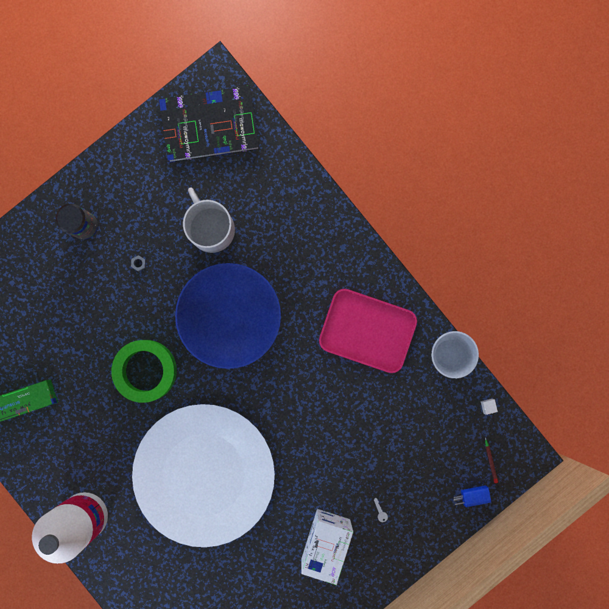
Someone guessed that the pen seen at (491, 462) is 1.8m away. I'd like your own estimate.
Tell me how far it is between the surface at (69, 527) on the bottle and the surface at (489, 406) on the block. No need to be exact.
0.8m

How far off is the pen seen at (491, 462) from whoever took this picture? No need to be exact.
2.2m

